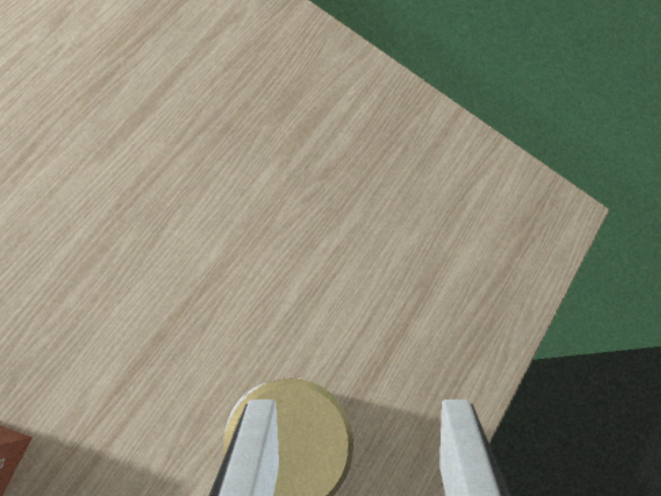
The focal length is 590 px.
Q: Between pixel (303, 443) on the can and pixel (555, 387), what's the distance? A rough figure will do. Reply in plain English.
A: Roughly 0.67 m.
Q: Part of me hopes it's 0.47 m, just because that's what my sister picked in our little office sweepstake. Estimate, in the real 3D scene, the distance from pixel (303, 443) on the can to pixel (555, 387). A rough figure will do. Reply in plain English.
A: About 0.67 m.
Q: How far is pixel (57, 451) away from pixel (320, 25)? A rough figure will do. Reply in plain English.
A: I'd say 0.4 m.
